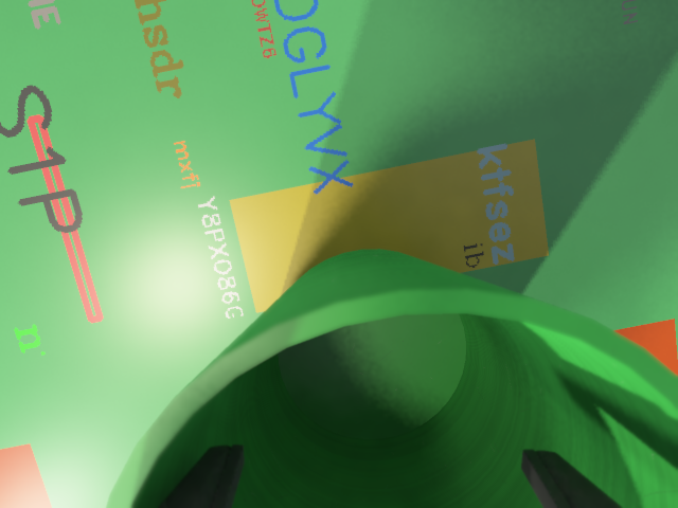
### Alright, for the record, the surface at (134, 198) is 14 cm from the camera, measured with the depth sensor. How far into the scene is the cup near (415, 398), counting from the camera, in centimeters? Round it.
15 cm

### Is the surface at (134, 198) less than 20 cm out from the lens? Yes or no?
yes

